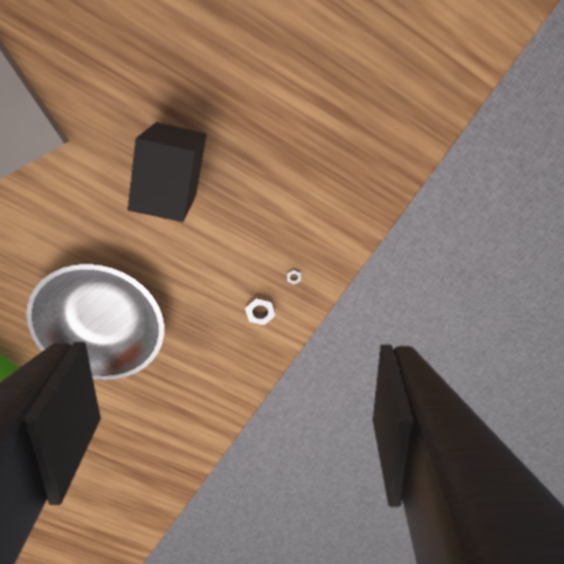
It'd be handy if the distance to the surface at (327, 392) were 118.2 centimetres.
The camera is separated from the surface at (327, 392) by 154 centimetres.
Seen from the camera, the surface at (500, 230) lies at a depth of 130.5 centimetres.
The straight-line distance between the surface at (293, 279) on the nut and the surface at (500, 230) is 109.2 centimetres.
